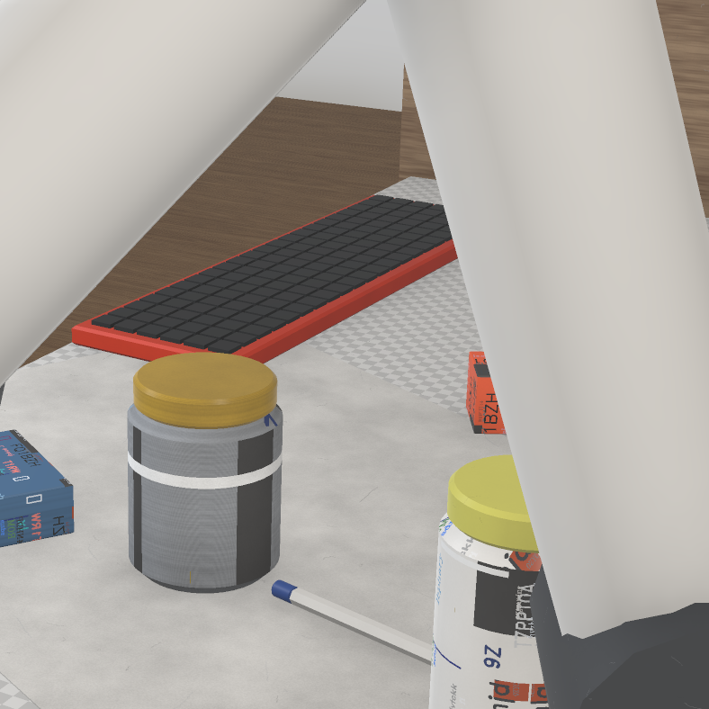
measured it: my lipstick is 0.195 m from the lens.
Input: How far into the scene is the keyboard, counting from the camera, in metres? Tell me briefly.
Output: 1.267 m or so.
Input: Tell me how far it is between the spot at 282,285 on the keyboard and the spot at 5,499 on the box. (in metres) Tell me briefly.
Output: They're about 0.428 m apart.
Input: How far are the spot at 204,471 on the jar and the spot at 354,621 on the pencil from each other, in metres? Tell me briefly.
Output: It's about 0.098 m.
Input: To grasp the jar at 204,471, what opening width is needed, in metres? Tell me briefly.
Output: Probably around 0.074 m.
